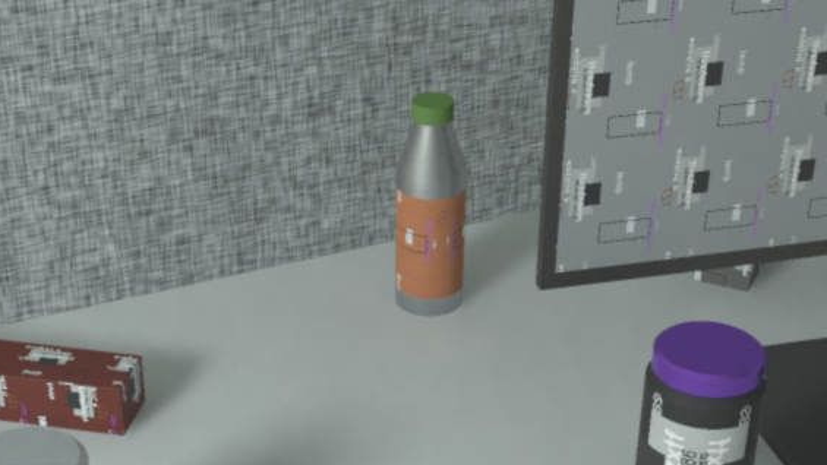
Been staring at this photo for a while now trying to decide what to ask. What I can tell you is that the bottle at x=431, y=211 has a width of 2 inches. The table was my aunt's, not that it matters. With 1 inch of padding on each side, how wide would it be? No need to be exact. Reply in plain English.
That would be 4 inches.
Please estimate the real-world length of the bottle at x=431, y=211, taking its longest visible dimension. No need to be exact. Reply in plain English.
The longest visible dimension of the bottle at x=431, y=211 is 7 inches.
